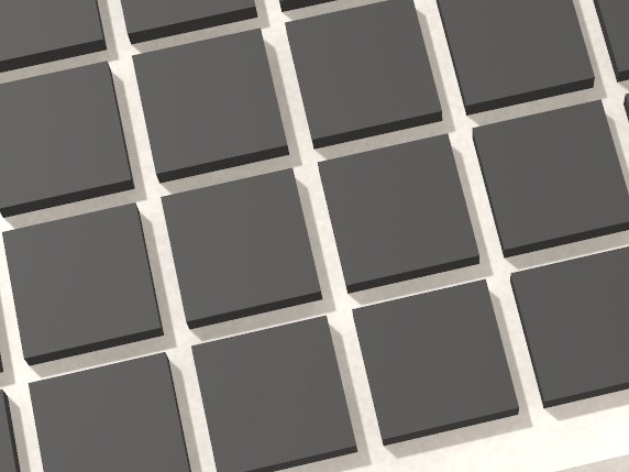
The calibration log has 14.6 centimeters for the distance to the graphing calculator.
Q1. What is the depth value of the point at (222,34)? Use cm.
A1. 24.7 centimetres.

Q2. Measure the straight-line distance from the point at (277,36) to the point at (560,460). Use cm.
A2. 6.4 centimetres.

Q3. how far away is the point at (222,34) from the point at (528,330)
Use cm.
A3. 5.4 centimetres.

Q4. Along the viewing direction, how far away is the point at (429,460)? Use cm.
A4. 22.6 centimetres.

